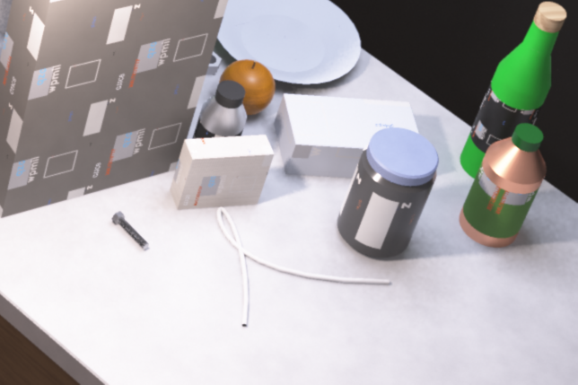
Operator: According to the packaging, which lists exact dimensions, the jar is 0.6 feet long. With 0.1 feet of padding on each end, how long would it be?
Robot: 0.8 feet
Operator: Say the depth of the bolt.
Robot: 9.2 feet
